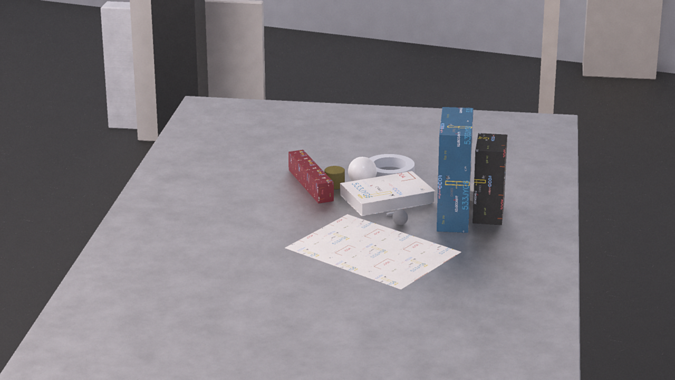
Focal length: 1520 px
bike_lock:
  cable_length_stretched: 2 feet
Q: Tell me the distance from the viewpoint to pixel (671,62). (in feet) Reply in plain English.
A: Estimated at 20.4 feet.
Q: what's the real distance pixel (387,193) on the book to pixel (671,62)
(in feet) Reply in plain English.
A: roughly 10.5 feet
